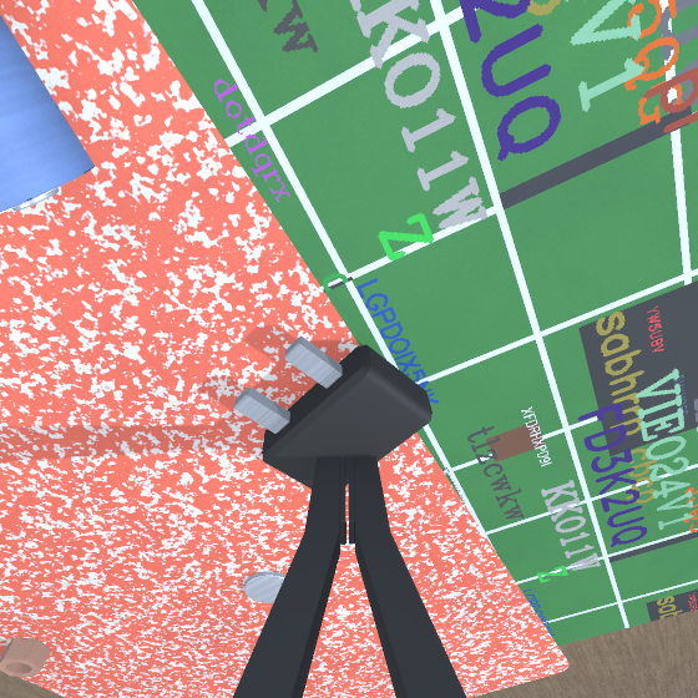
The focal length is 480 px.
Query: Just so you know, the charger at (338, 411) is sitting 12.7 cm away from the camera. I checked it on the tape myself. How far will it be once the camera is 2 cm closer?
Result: It works out to 10.7 cm.
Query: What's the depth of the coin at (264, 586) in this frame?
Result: It's 19.2 cm away.
